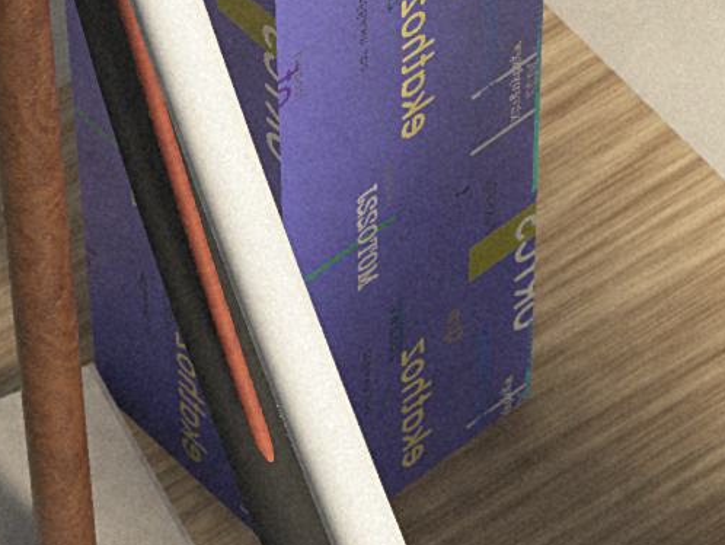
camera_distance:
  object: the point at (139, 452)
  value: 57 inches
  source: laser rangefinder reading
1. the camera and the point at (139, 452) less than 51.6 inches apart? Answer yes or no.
No.
